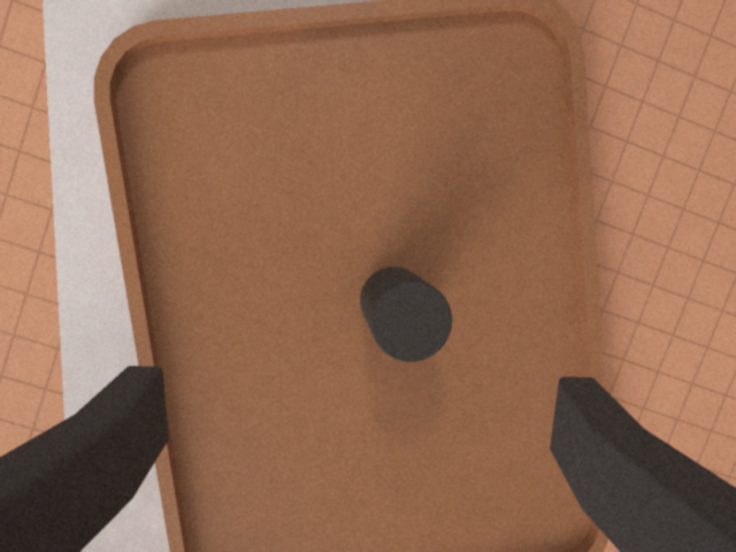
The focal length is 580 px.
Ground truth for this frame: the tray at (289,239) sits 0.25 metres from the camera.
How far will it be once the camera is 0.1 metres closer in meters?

0.15 metres

